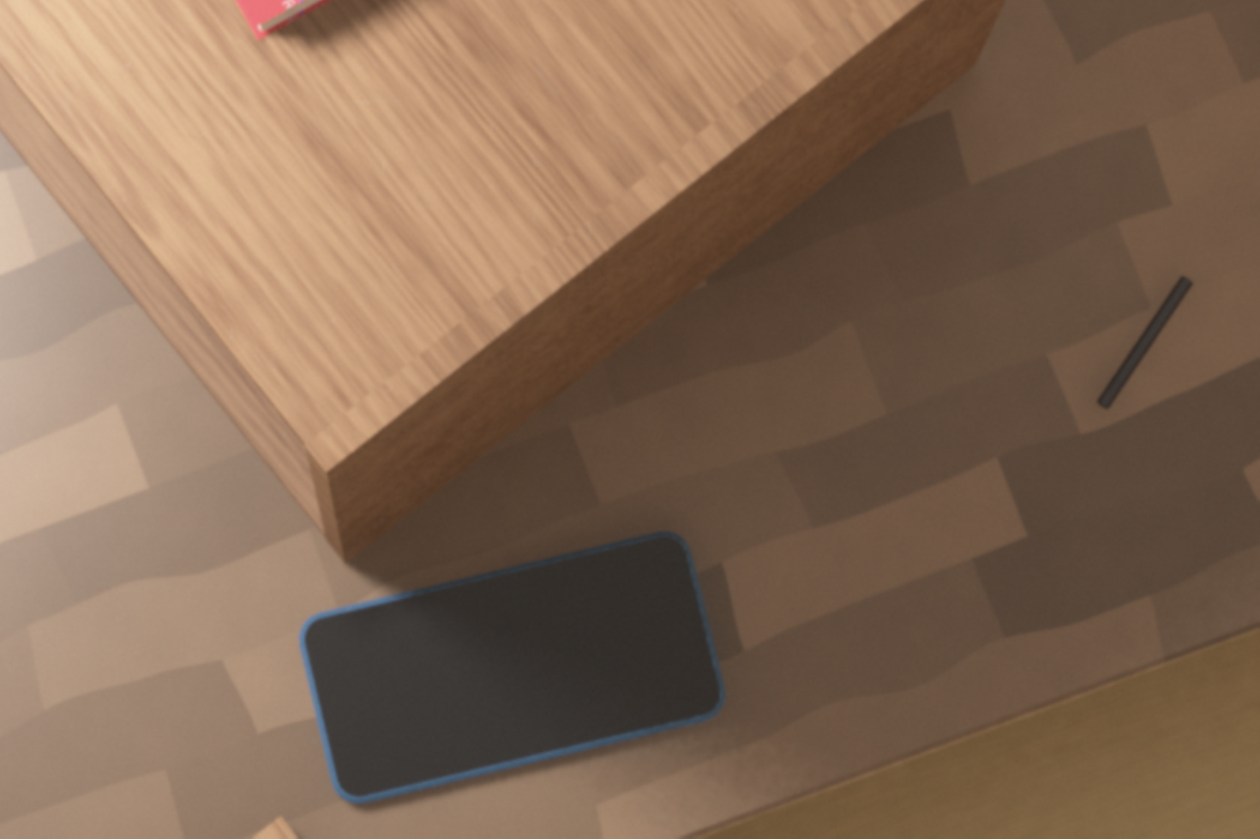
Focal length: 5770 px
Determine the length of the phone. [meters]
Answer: About 0.14 m.
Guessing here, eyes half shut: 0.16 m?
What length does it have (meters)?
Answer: About 0.14 m.
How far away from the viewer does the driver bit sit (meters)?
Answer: About 2.1 m.
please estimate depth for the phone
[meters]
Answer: About 2.08 m.
